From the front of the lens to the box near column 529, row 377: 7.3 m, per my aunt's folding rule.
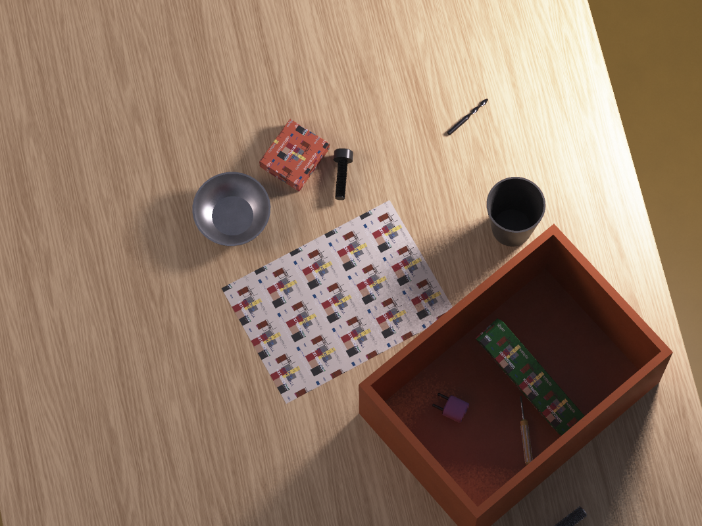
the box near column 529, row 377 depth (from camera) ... 7.3 m
